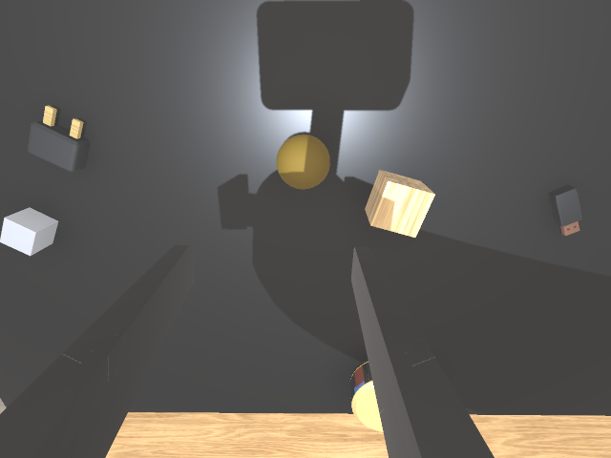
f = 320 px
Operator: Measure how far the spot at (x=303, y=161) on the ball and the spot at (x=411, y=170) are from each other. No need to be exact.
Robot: Somewhere around 0.1 m.
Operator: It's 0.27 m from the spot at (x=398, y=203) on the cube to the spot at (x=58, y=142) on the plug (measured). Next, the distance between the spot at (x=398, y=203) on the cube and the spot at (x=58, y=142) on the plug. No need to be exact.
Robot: I get 0.27 m.
